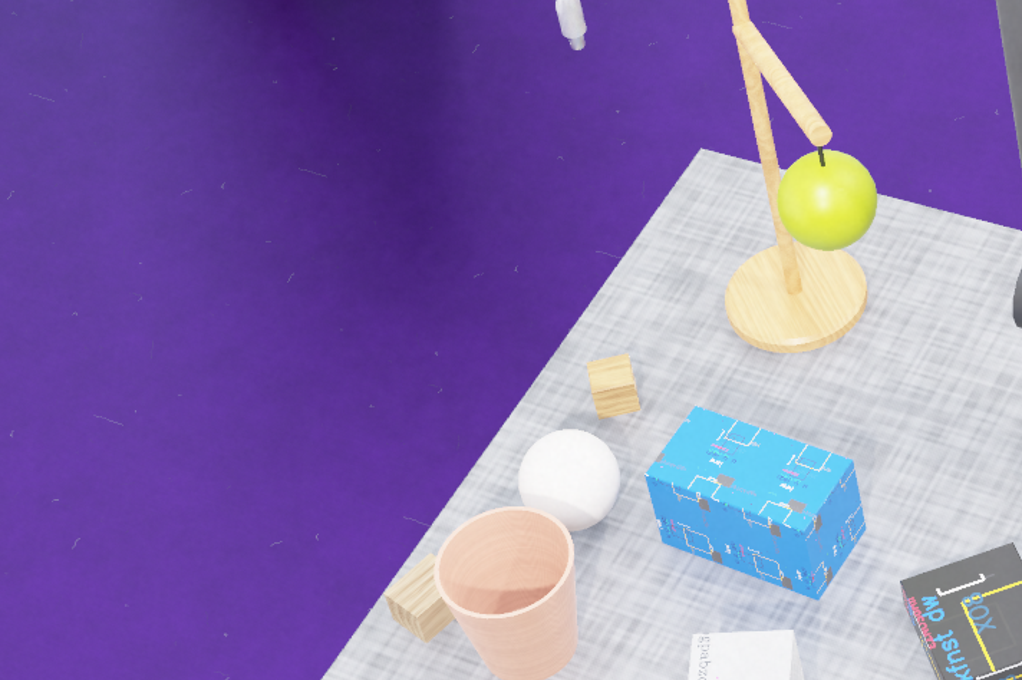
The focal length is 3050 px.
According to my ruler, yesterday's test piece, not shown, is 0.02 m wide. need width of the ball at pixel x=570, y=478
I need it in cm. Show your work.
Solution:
Distance from the camera ~ 198.1 cm
Edges: (528, 452), (613, 502)
Apparent size = sqrt((613 - 528)**2 + (502 - 452)**2) = 99 px
Actual size = distance from the camera * apparent size / focal length = 198.1 * 99 / 3050 = 6.4 cm
